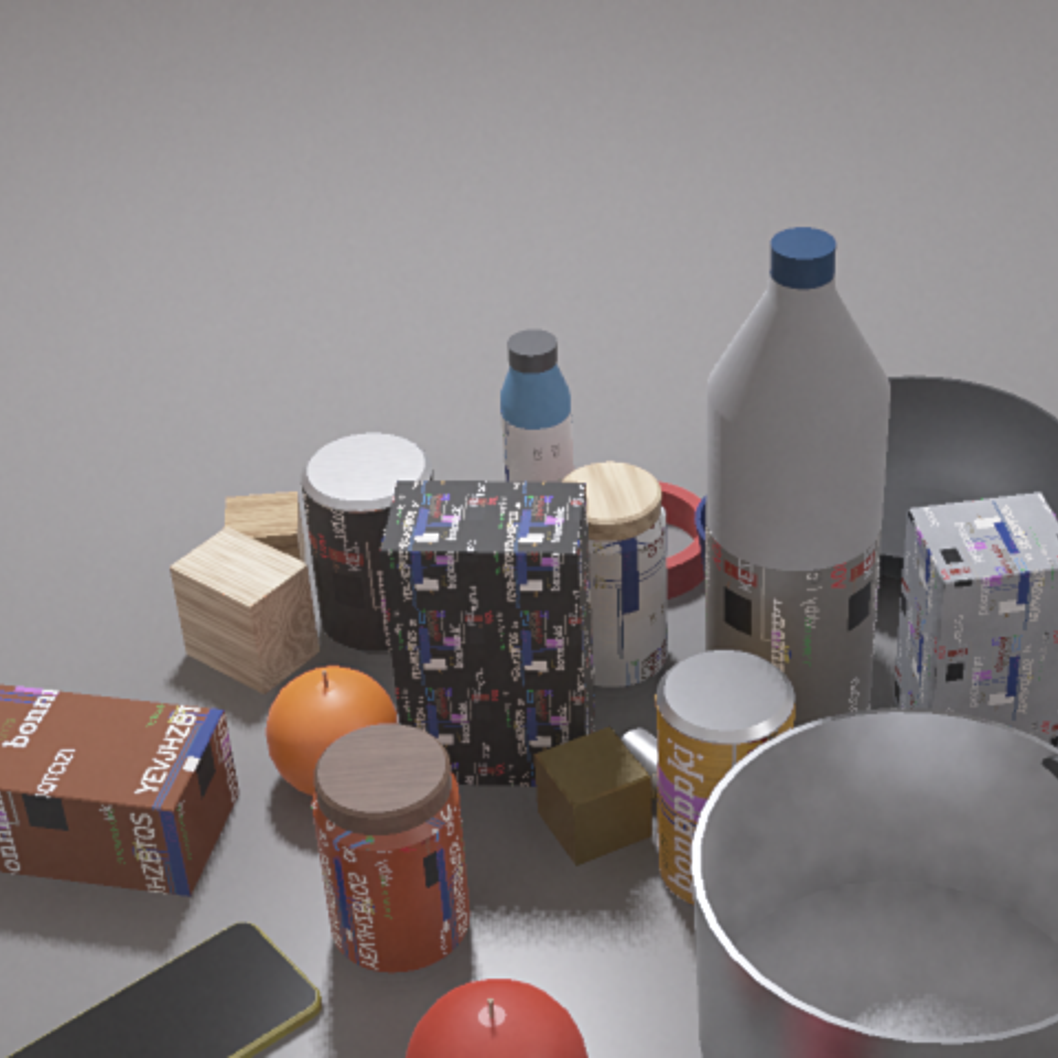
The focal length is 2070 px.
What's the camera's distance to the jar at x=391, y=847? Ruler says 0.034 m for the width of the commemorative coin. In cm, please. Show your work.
Real size ≈ 6.6 cm
Edge pixels: (321, 854), (462, 841)
Size in the image = √((462 - 321)² + (854 - 841)²) = 142 px
Depth = focal length · real size / size in the image = 2070 · 6.6 / 142 = 96.2 cm
